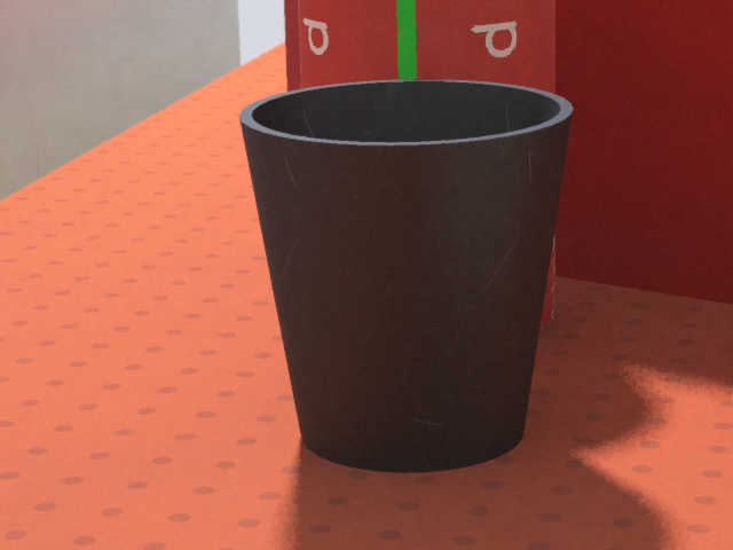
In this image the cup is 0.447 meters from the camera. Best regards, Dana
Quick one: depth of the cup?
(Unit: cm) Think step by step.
Distance ≈ 44.7 cm, as given
No estimate is needed, so the answer is 44.7 cm.
